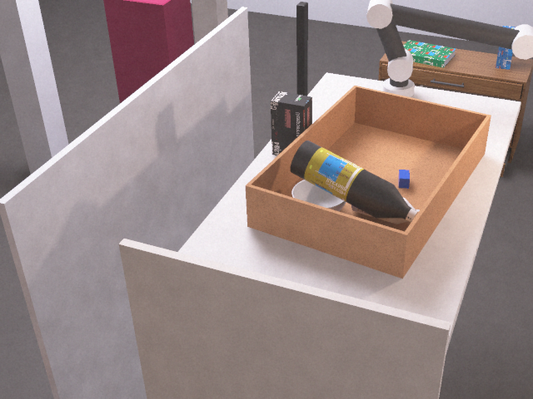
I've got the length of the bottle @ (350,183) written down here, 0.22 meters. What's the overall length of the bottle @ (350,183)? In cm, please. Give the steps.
True size = 22.0 cm (as stated)
So the length is 22.0 cm.
